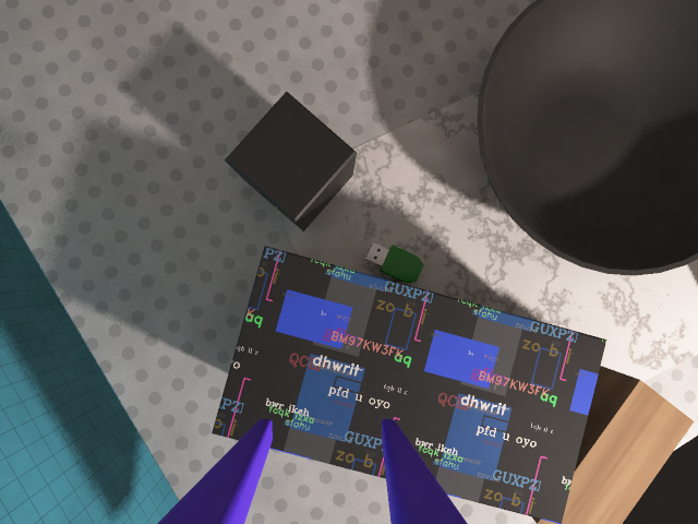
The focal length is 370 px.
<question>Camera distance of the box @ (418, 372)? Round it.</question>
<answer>17 centimetres</answer>
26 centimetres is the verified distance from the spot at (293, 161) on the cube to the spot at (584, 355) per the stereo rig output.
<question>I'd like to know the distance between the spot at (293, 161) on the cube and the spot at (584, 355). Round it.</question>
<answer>26 centimetres</answer>
